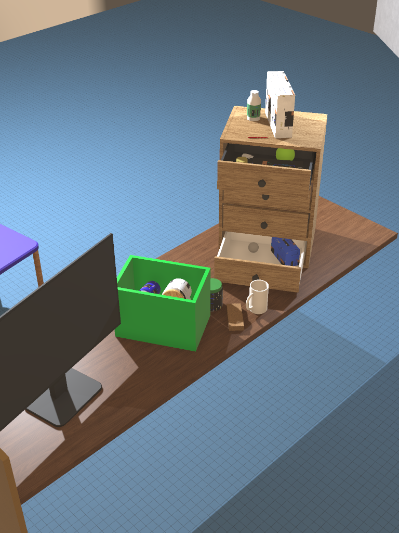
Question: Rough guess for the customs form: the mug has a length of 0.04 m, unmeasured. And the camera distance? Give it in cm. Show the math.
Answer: Physical span ≈ 12.5 cm
Opposite edges: (256, 313), (258, 279)
Apparent span = √((258 - 256)² + (313 - 279)²) = 34 px
Focal length ≈ 740 px
Depth = focal length · physical span / apparent span = 740 · 12.5 / 34 = 272.1 cm
